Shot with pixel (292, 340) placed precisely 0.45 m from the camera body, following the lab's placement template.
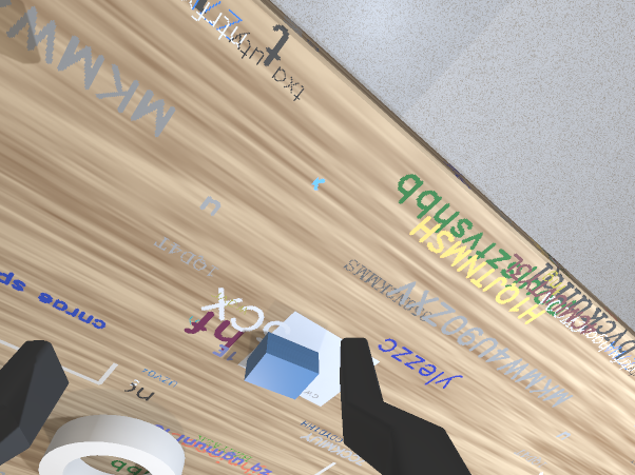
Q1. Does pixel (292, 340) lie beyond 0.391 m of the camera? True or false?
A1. True.

